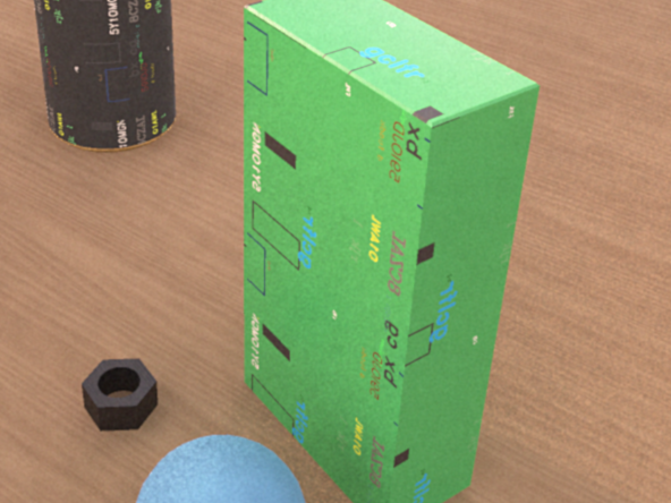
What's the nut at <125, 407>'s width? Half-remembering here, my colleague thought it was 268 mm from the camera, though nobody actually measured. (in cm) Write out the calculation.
Depth ≈ 39.6 cm
Edge pixels: (83, 396), (157, 393)
Apparent size = sqrt((157 - 83)^2 + (396 - 393)^2) = 74 px
Focal length ≈ 1010 px
True size = depth * apparent size / focal length = 39.6 * 74 / 1010 = 2.9 cm
